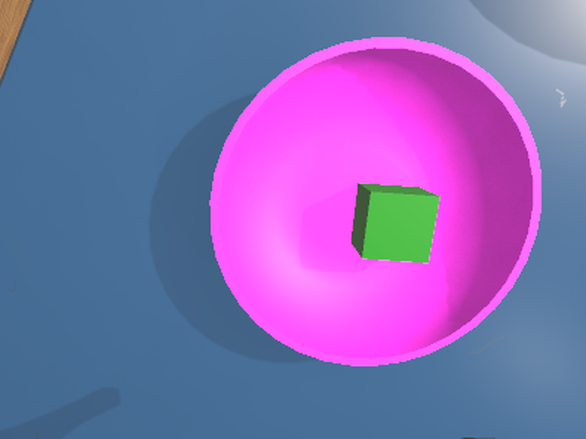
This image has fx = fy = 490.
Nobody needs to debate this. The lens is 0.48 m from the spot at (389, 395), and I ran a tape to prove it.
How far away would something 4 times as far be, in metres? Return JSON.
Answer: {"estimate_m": 1.92}
